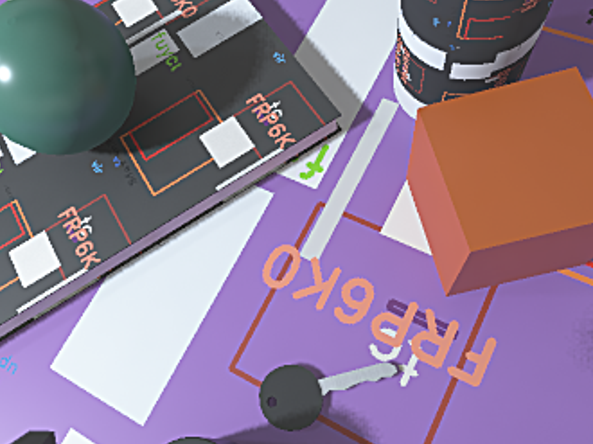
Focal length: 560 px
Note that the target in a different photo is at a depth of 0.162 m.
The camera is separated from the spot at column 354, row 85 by 0.273 m.
